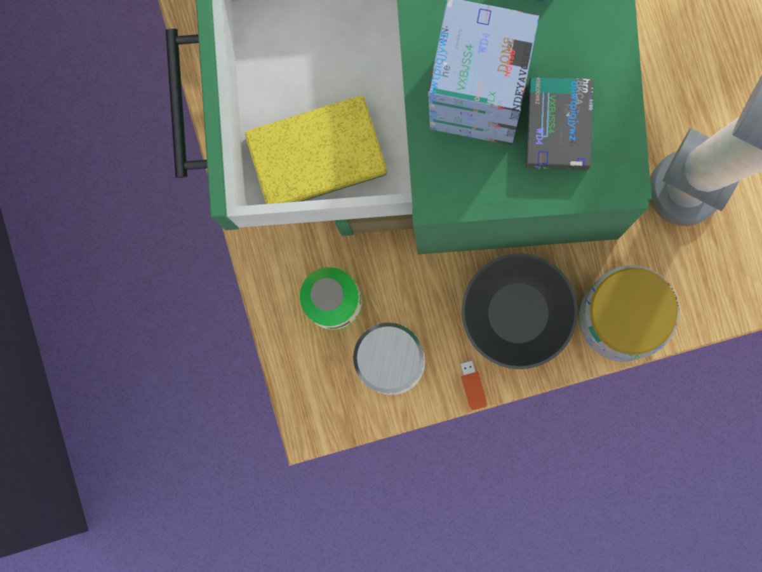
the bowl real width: 11 centimetres
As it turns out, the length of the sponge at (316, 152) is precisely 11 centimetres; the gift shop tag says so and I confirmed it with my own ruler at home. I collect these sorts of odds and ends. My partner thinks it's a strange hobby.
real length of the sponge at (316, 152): 11 centimetres
